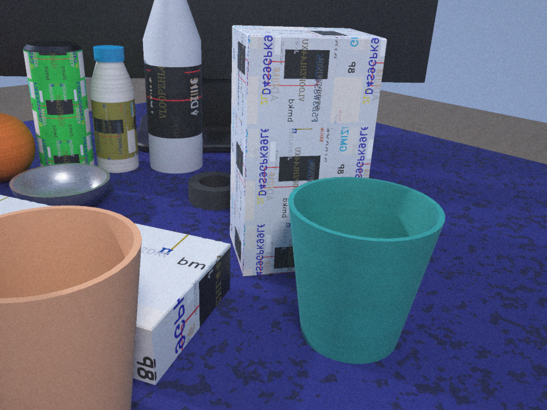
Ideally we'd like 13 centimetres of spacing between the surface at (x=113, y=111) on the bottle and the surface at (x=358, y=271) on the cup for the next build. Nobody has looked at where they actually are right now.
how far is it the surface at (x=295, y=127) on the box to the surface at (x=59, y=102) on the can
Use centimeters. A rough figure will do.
28
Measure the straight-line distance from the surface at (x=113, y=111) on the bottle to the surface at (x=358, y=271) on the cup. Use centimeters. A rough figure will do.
36
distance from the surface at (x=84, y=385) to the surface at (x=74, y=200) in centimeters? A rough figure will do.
27
